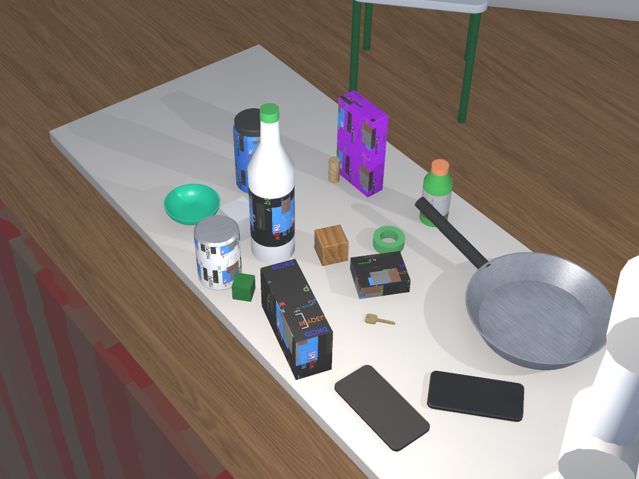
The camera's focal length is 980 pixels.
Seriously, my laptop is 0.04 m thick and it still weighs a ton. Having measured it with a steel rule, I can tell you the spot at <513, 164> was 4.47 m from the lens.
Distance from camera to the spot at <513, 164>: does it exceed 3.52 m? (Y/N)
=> Y
